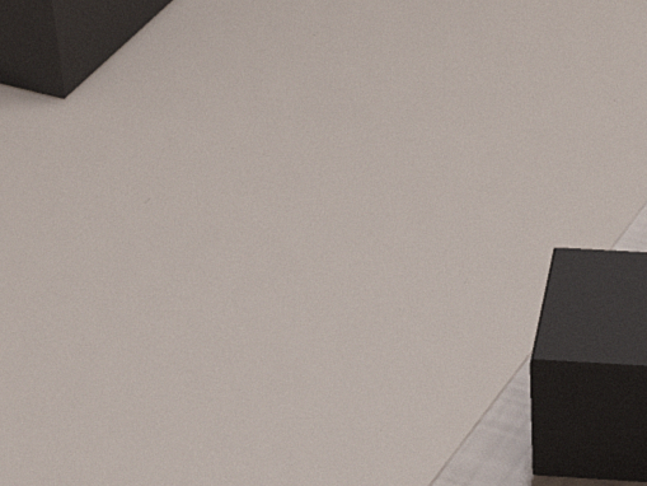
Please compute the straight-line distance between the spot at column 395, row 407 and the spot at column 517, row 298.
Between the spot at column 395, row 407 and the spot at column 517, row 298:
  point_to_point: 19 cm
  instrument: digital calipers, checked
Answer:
19 cm.
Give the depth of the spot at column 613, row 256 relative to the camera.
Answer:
90.3 cm.
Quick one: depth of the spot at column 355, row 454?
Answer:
249.4 cm.
